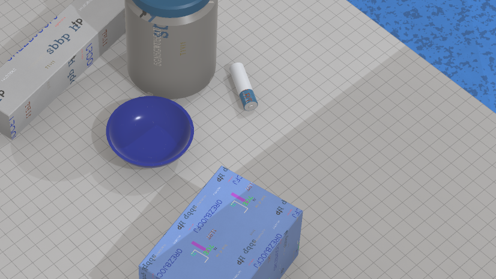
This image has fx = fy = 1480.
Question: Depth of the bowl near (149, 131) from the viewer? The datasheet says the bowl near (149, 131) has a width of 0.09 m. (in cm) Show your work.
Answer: Actual span ≈ 9.0 cm (given)
Opposite edges: (105, 132), (193, 132)
Span in pixels = 193 - 105 = 88 px
Distance = focal length · actual span / span in pixels = 1480 · 9.0 / 88 = 151.4 cm
